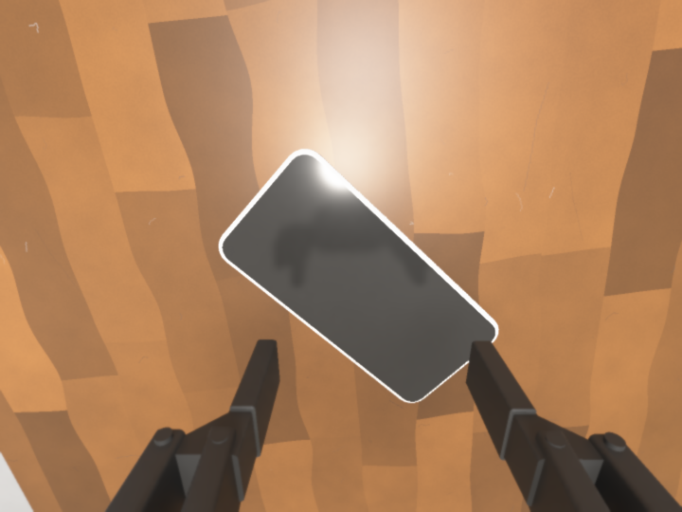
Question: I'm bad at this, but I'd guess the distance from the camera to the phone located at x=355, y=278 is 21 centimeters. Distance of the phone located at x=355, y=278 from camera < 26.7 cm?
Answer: yes

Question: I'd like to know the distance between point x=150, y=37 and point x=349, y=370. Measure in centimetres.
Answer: 19.1 cm

